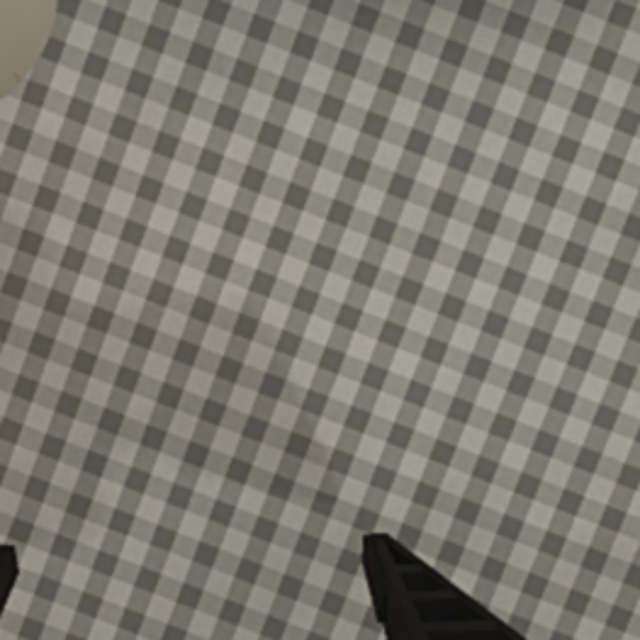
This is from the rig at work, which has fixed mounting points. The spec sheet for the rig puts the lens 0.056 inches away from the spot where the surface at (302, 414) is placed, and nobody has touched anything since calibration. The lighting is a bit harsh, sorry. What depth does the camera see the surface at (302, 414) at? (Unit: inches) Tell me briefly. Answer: It looks closer to 5.6 inches, so I'd double-check that 0.056 inches.
